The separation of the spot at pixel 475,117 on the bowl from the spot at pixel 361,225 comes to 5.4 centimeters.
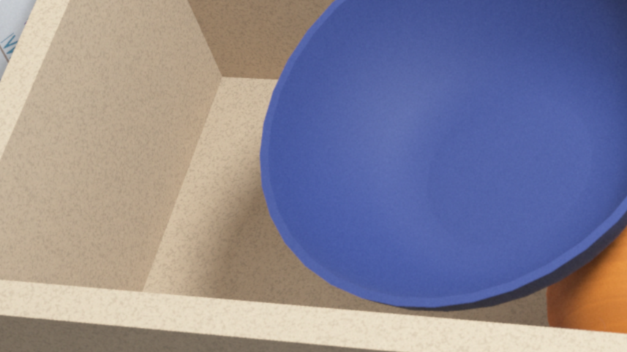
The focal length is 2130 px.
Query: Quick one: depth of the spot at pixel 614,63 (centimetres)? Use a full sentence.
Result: The distance between the lens and the spot at pixel 614,63 is 67.8 centimeters.
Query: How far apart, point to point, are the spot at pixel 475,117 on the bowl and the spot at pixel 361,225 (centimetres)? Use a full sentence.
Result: The distance from the spot at pixel 475,117 on the bowl to the spot at pixel 361,225 is 5.4 centimeters.
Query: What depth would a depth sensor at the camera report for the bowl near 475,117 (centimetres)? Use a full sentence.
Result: The range from the camera to the bowl near 475,117 is 70.1 centimeters.
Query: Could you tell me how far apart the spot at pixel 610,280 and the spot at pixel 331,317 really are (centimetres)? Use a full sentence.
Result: The segment joining the spot at pixel 610,280 and the spot at pixel 331,317 has a length of 9.1 centimeters.
